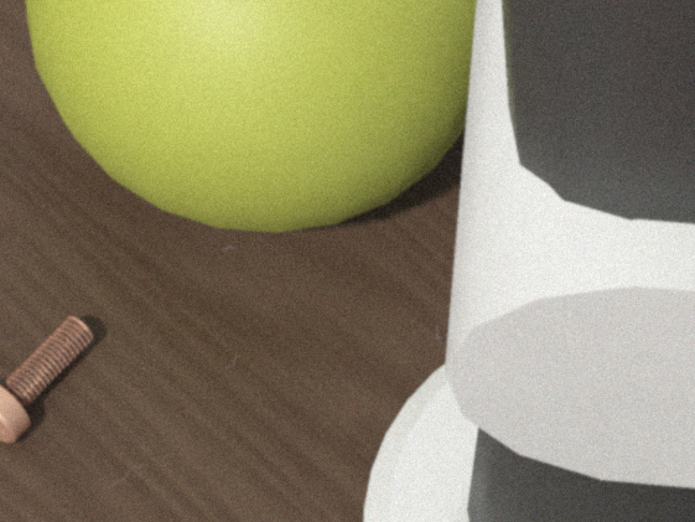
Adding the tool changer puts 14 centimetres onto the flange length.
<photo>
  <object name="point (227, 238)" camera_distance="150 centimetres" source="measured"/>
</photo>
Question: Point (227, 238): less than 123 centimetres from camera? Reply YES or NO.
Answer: NO

